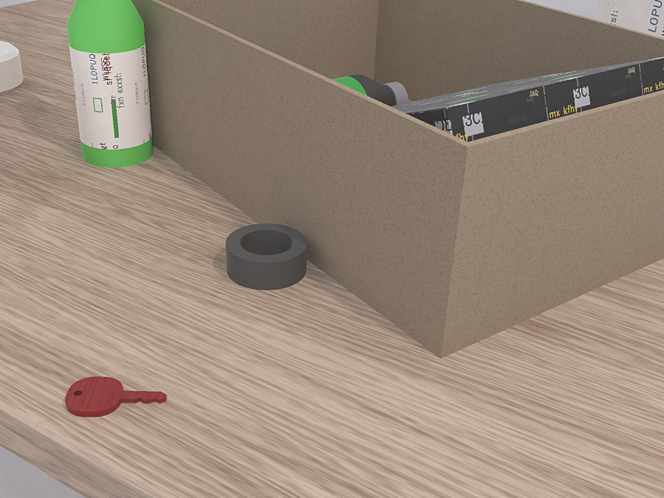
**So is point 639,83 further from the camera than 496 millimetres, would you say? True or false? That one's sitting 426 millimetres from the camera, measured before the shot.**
false

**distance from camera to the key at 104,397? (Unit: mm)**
322 millimetres

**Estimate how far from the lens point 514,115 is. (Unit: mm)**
376 millimetres

